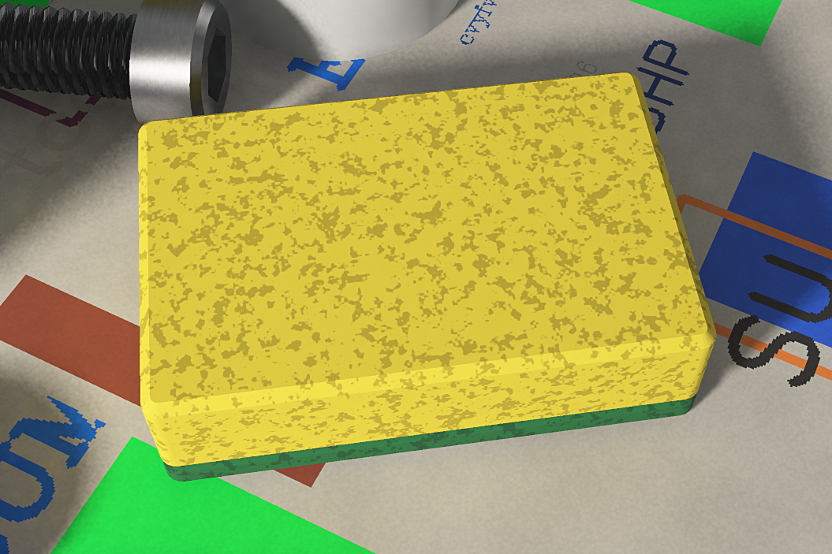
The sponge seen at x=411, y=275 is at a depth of 245 mm.
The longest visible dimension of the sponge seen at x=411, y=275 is 104 mm.
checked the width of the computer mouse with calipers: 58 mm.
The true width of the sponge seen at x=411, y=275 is 72 mm.
